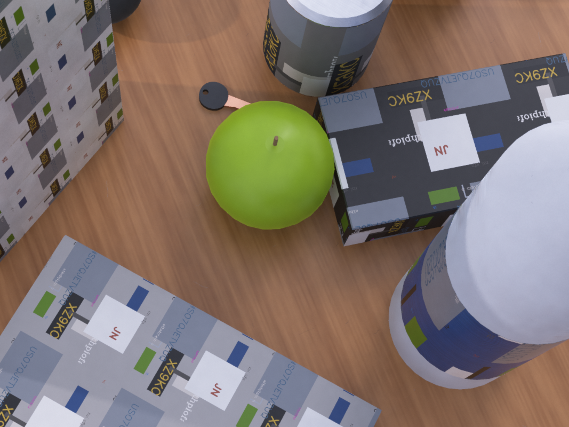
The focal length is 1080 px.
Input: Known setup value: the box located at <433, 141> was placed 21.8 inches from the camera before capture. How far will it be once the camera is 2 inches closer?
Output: That would be 19.8 inches.
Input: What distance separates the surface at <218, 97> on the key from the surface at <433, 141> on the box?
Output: 4.6 inches
